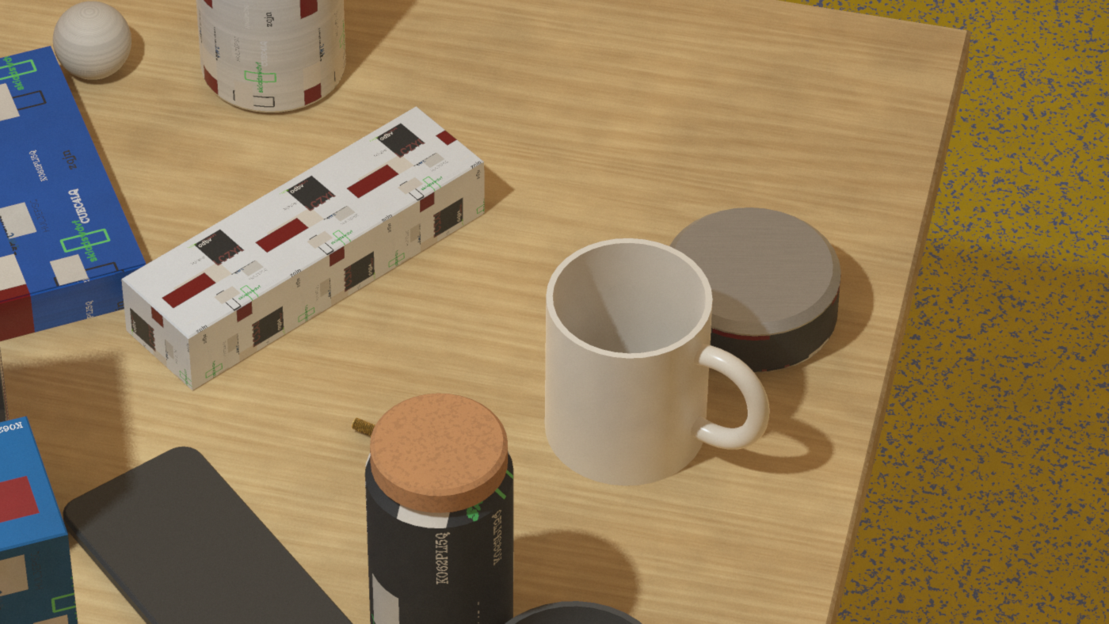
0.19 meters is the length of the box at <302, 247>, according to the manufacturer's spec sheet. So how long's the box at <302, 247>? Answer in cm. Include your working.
Real span ≈ 19.0 cm (as stated)
There's nothing to calculate: the length is 19.0 cm.
